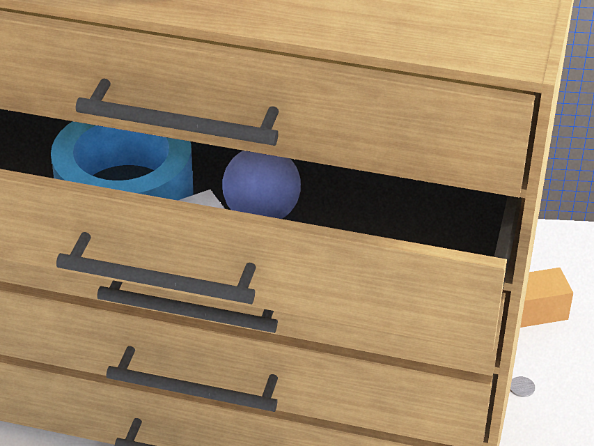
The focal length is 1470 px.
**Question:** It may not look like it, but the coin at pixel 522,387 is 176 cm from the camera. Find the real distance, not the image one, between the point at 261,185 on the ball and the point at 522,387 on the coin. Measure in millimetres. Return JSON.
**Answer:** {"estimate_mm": 540}

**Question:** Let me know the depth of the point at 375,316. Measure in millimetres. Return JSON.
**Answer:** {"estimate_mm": 1318}

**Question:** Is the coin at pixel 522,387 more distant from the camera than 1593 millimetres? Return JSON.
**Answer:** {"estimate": true}

